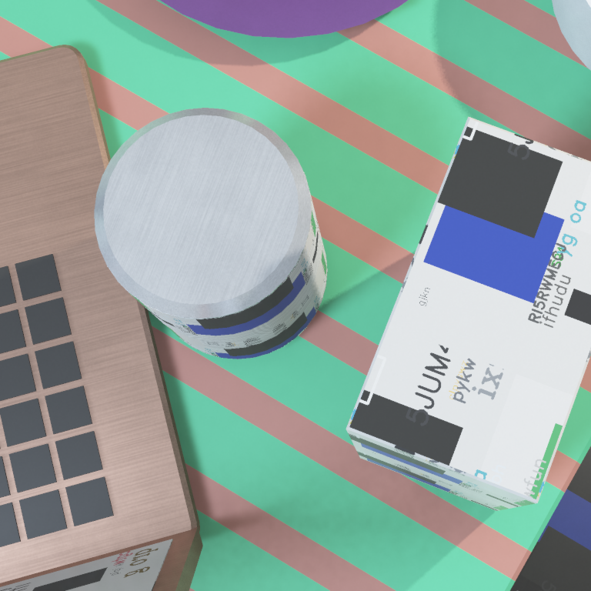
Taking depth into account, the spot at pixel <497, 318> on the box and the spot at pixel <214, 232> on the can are 10.7 cm apart.
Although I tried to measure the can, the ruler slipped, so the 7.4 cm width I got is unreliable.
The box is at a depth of 37.3 cm.
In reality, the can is 7.2 cm wide.
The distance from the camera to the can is 42.1 cm.
